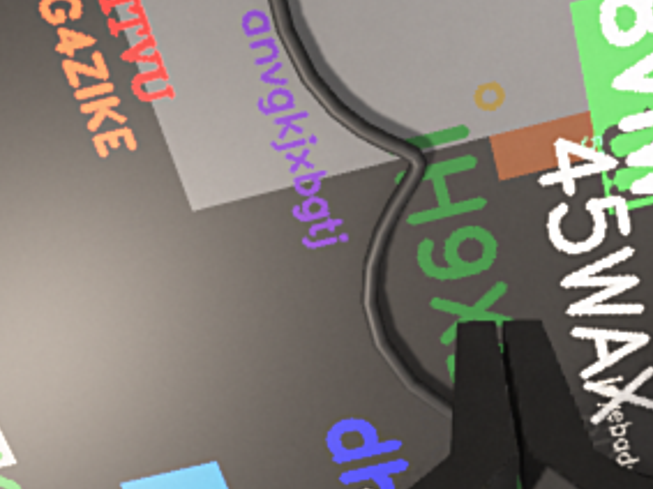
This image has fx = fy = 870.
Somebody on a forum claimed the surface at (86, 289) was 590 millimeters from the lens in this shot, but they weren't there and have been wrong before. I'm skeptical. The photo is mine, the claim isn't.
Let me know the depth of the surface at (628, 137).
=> Approximately 215 millimeters.
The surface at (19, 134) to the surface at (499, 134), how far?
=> Approximately 120 millimeters.
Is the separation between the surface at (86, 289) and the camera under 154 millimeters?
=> No.
